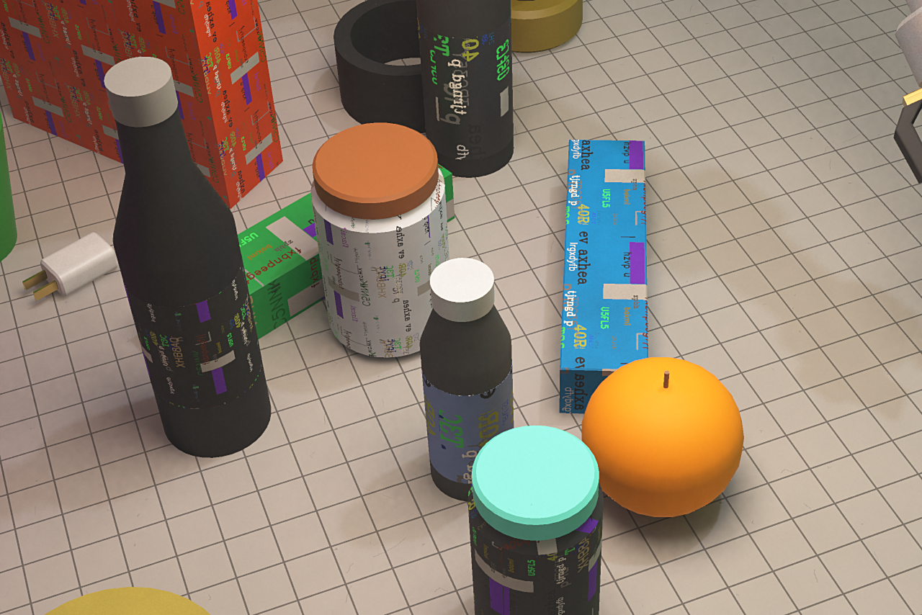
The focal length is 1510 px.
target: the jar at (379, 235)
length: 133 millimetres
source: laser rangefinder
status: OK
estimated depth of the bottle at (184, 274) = 727 millimetres.
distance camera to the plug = 910 millimetres.
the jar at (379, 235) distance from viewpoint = 796 millimetres.
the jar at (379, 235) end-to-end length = 133 millimetres.
